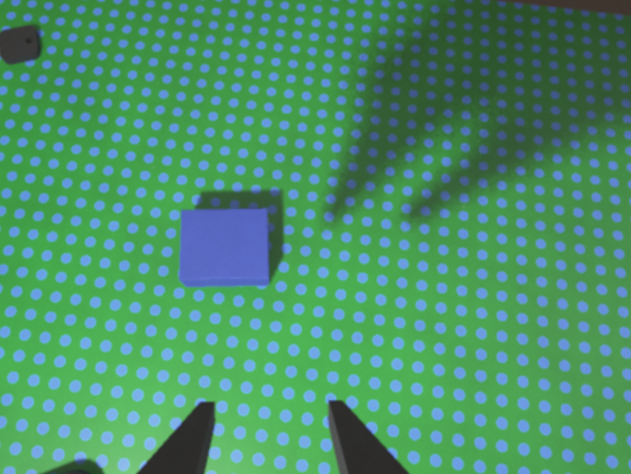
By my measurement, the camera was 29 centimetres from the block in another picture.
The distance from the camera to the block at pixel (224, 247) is 21 centimetres.
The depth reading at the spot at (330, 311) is 22.6 centimetres.
